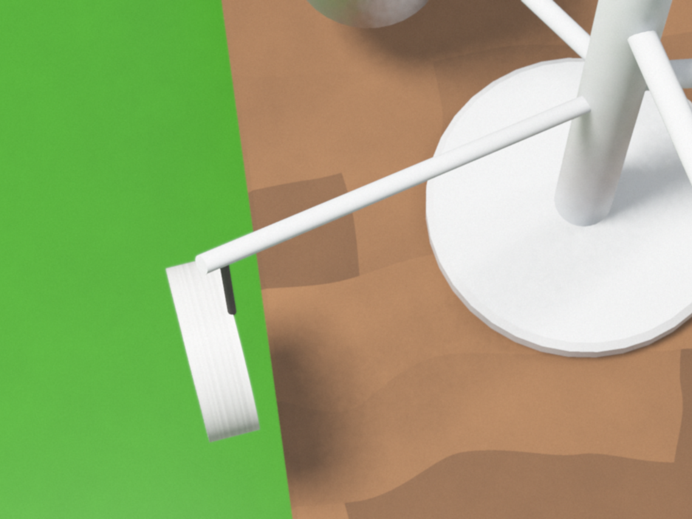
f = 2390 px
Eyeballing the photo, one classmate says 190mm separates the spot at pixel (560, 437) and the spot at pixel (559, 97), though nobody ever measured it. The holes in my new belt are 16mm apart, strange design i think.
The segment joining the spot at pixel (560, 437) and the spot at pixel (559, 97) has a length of 144mm.
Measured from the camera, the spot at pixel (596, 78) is 848mm away.
